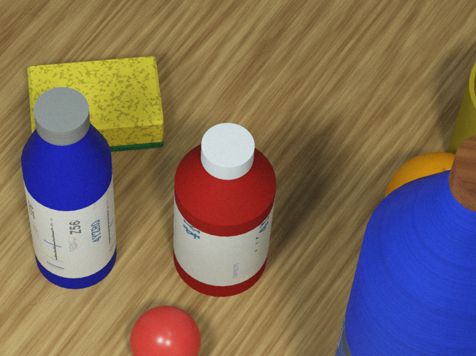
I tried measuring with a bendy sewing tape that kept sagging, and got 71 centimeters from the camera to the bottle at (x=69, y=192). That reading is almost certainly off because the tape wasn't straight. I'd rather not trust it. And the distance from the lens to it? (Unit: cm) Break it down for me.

Actual size ≈ 5.1 cm
Edge pixels: (25, 191), (113, 185)
Size in pixels = √((113 - 25)² + (191 - 185)²) = 88 px
Focal length ≈ 1470 px
Depth = focal length × actual size / size in pixels = 1470 × 5.1 / 88 = 85.2 cm
